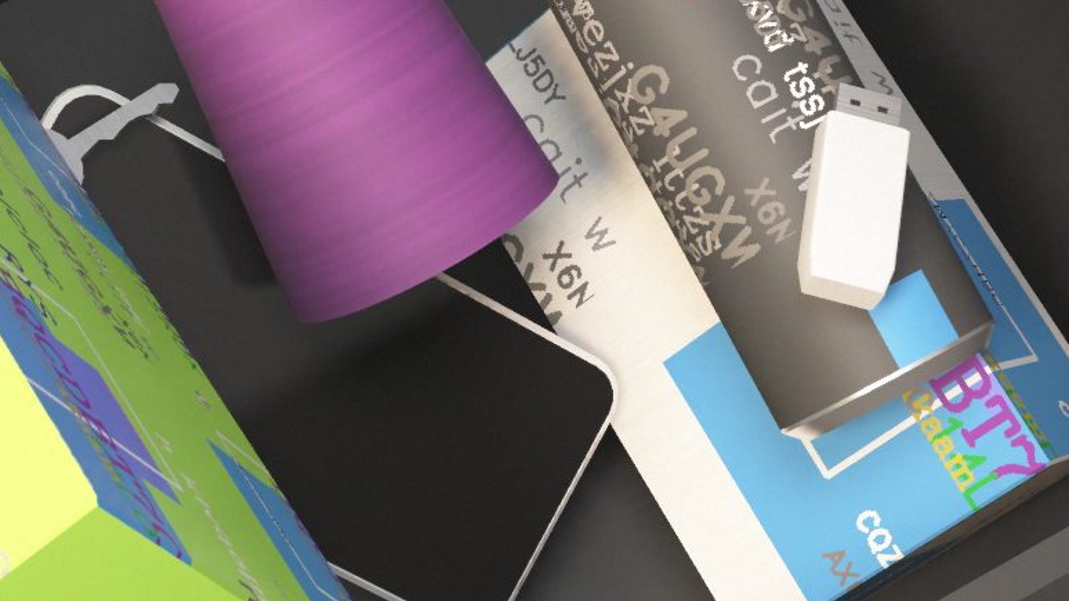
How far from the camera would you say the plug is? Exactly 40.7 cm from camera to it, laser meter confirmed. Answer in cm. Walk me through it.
Distance from the camera = 40.7 cm (from the question)
There's nothing to calculate: the depth is 40.7 cm.
